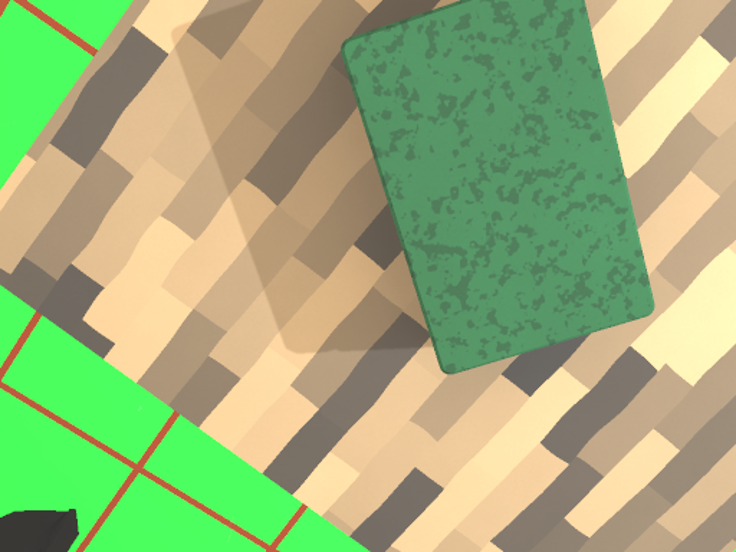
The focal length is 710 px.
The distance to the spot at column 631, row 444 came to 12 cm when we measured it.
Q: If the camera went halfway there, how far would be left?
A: Going by the figure you gave, it's 6 cm.
